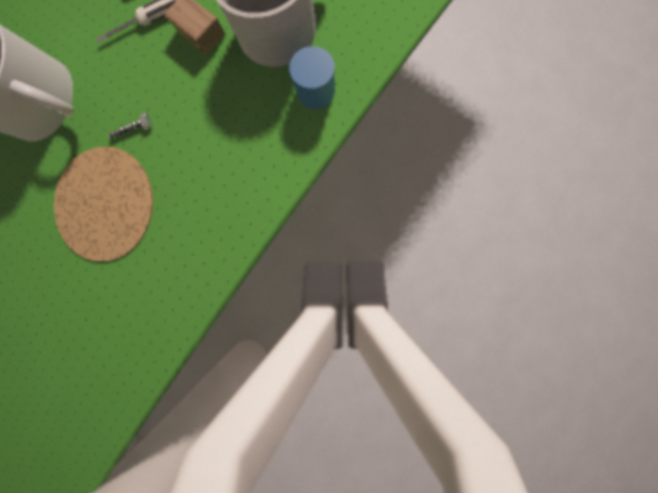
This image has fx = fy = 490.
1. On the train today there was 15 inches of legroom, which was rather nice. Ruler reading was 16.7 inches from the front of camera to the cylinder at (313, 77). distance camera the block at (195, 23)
~17.9 inches.
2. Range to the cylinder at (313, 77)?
16.7 inches.
